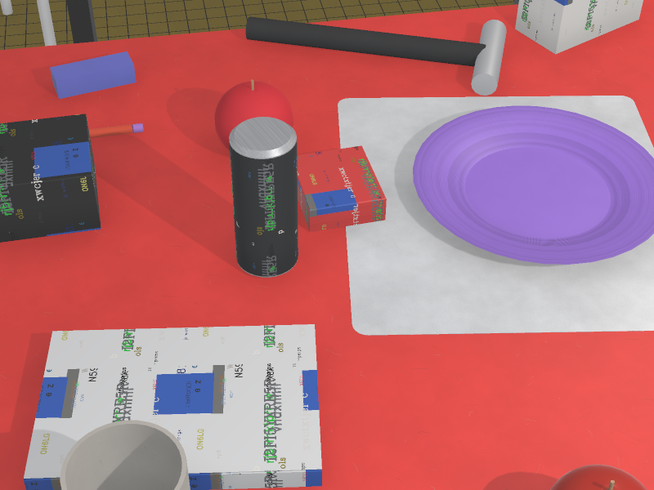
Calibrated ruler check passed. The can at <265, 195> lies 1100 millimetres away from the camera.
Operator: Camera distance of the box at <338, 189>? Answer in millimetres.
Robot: The camera is 1245 millimetres from the box at <338, 189>.
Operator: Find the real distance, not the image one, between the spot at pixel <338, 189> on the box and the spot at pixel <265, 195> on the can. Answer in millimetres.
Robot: It comes to 165 millimetres.
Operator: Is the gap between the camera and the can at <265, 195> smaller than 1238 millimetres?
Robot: yes
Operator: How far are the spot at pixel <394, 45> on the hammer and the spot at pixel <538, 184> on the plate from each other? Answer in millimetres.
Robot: Straight line: 323 millimetres.
